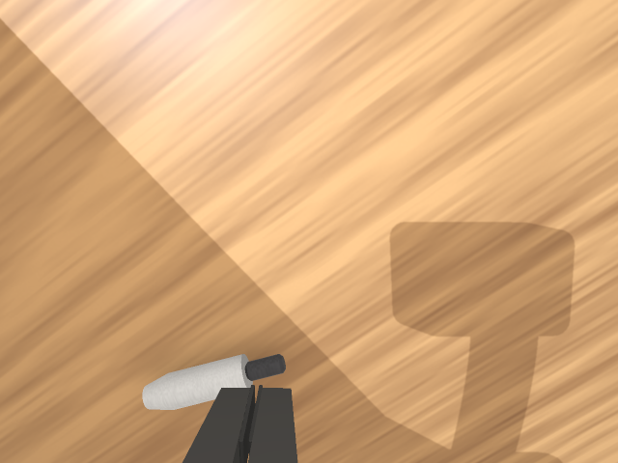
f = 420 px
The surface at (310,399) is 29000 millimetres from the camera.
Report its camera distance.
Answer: Roughly 131 millimetres. The 29000 millimetres figure must have the wrong number or unit.
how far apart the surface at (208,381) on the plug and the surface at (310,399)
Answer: 33 millimetres
